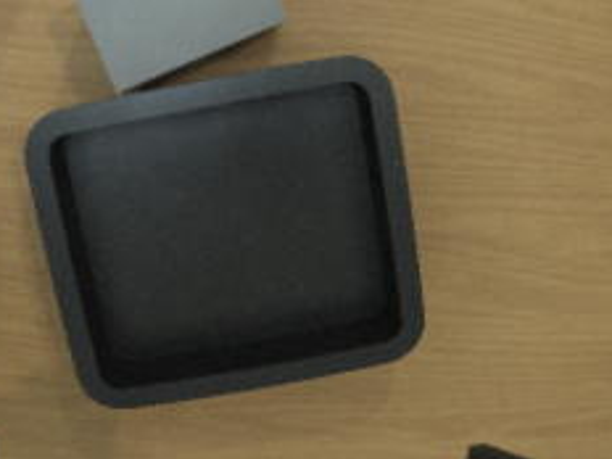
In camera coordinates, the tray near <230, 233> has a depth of 22.7 centimeters.
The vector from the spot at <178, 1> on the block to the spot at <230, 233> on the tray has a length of 7.8 centimeters.
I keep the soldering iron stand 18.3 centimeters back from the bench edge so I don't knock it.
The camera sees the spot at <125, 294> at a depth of 22.7 centimeters.
